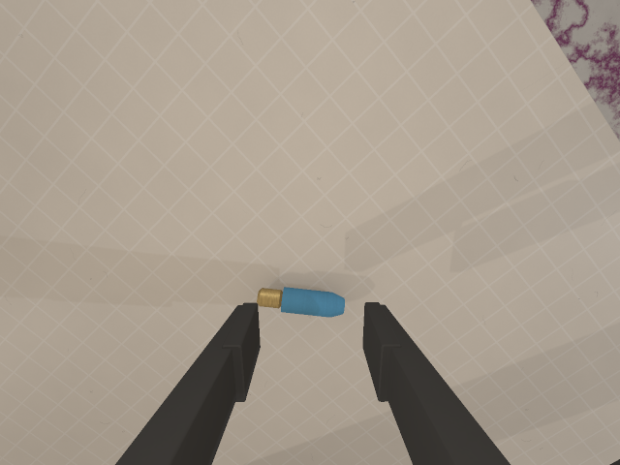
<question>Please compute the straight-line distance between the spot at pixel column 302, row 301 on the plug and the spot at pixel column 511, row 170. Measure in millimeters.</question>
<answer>131 mm.</answer>
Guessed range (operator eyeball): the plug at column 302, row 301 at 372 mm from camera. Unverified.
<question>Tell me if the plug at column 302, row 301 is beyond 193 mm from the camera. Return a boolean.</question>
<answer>False</answer>
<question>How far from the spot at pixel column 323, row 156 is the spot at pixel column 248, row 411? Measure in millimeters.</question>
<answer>173 mm.</answer>
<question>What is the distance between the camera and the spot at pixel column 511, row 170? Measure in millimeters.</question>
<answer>141 mm.</answer>
